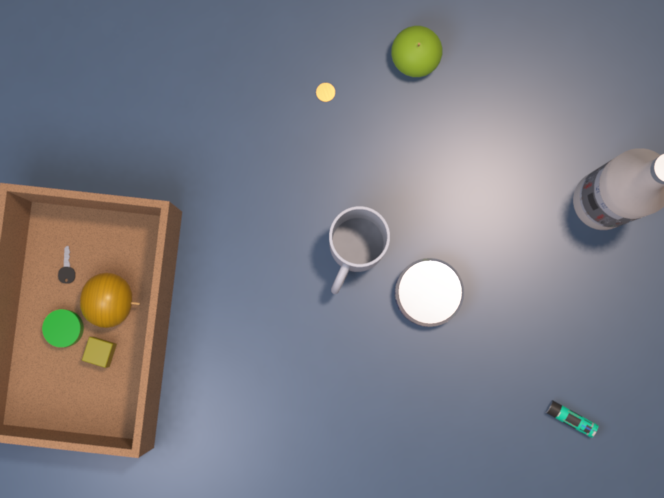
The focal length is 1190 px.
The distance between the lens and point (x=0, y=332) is 1.4 meters.
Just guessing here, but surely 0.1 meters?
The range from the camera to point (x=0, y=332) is 1.4 meters.
